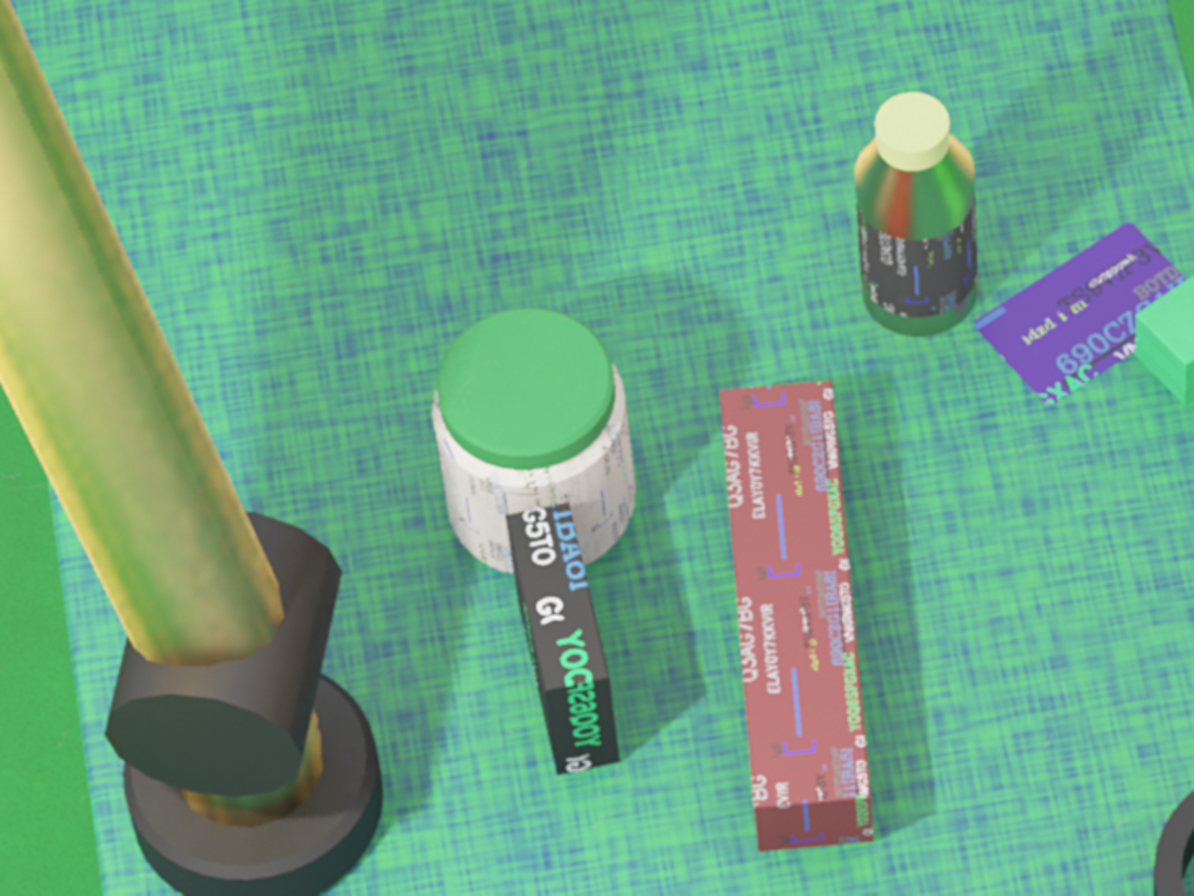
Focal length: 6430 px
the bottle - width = 0.05 m
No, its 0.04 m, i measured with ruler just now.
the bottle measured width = 0.04 m
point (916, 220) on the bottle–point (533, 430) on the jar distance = 0.15 m
